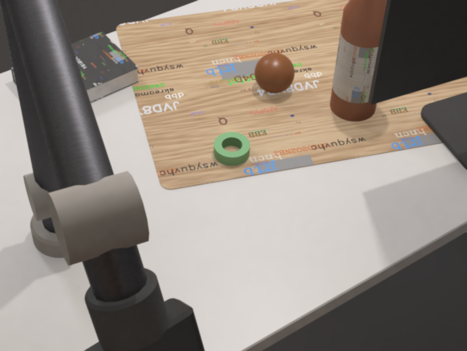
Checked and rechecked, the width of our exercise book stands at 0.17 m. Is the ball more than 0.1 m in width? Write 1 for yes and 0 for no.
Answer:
0
